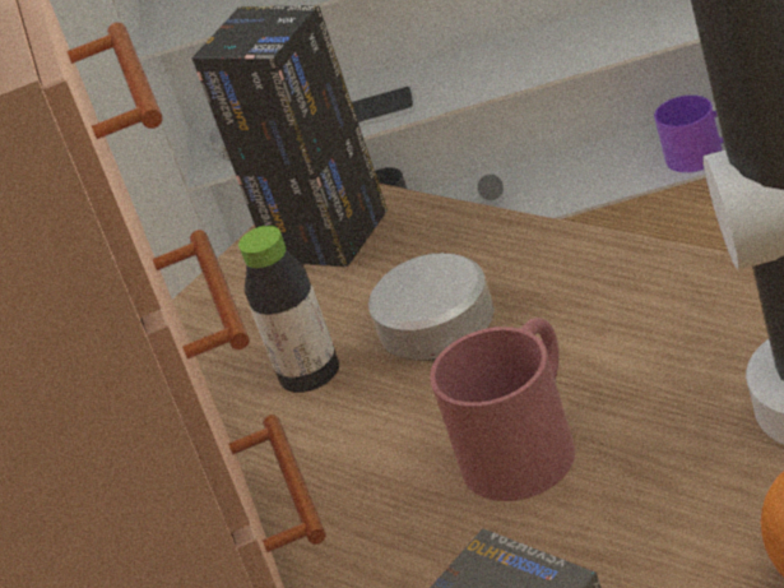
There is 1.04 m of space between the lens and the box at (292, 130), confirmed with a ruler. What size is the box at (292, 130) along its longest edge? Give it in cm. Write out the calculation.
Depth = 104.0 cm (given)
Edge pixels: (247, 7), (333, 265)
Span in the image = sqrt((333 - 247)**2 + (265 - 7)**2) = 272 px
Focal length ~ 1900 px
Physical span = depth * span in the image / focal length = 104.0 * 272 / 1900 = 14.9 cm
